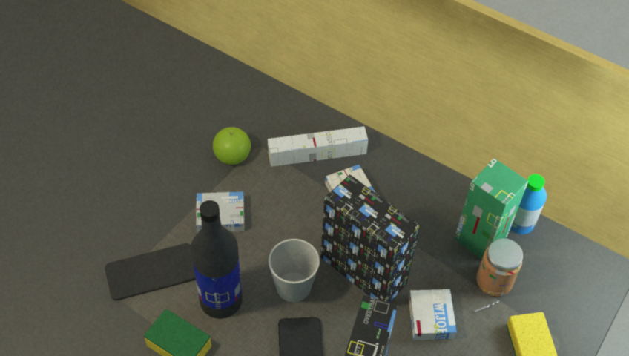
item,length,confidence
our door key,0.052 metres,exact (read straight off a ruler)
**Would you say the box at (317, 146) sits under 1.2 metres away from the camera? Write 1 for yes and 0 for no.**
0

